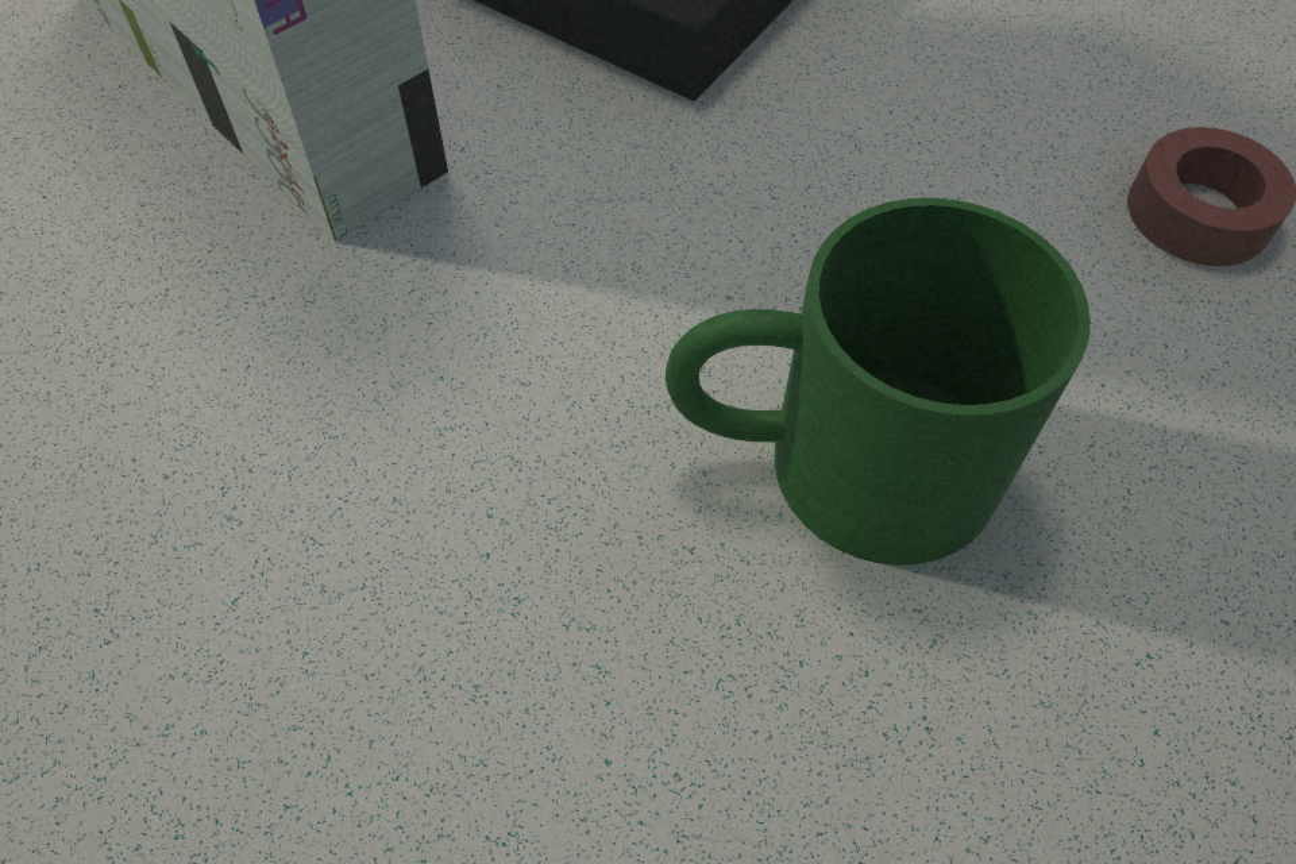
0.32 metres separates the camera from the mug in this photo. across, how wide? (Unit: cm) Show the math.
Distance ≈ 32.0 cm (as stated)
Edge pixels: (782, 489), (1021, 223)
Span in pixels = sqrt((1021 - 782)^2 + (489 - 223)^2) = 358 px
Focal length ≈ 1100 px
Actual span = distance * span in pixels / focal length = 32.0 * 358 / 1100 = 10.4 cm
